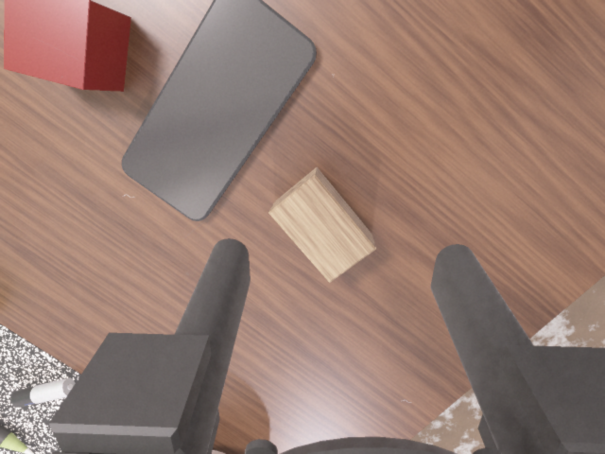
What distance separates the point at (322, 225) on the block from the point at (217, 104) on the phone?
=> ~10.1 cm.
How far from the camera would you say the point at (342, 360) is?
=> ~31.2 cm.
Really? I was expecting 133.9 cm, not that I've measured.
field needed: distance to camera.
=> ~31.2 cm.
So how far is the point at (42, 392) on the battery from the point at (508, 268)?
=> ~37.5 cm.
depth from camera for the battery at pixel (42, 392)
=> ~32.6 cm.
